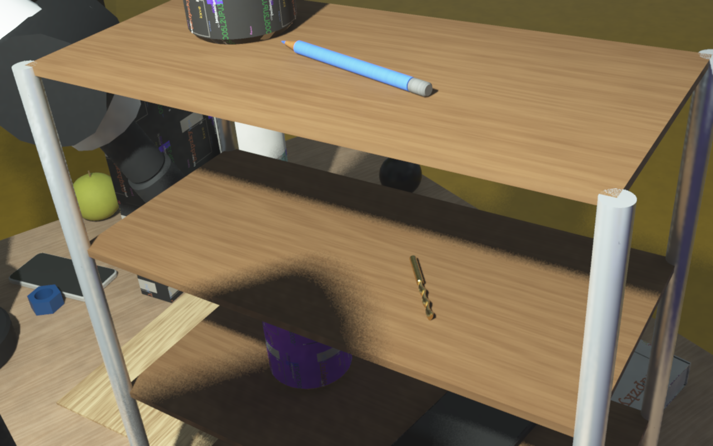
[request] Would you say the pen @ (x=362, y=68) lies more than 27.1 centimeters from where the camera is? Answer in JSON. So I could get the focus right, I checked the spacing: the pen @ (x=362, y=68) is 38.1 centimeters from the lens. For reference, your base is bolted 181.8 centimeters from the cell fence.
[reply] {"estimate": true}
